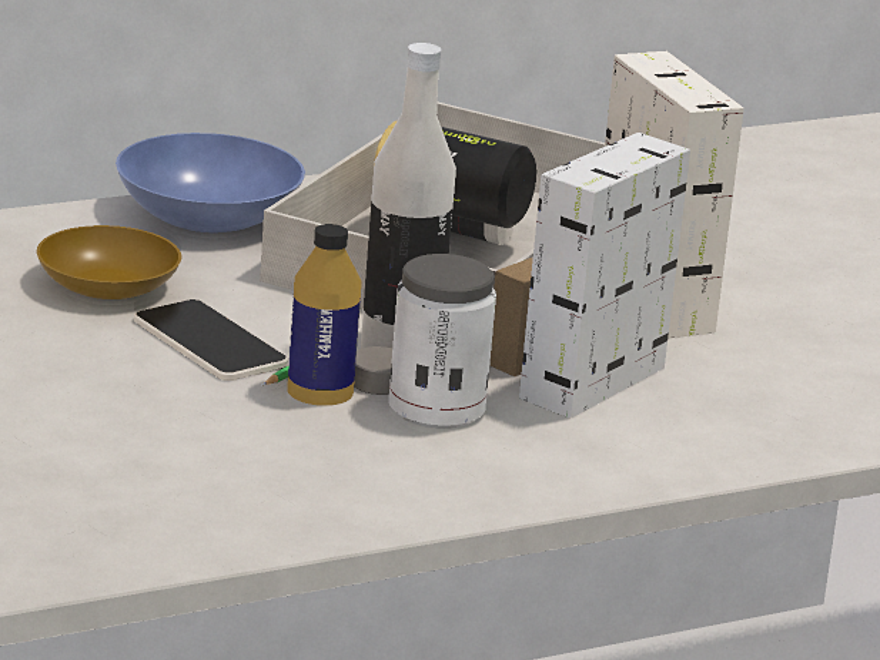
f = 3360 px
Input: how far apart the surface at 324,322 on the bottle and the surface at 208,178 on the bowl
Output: 0.52 meters
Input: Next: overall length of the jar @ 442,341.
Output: 0.16 meters
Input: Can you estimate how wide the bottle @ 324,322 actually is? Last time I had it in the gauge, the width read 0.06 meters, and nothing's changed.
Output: 0.06 meters
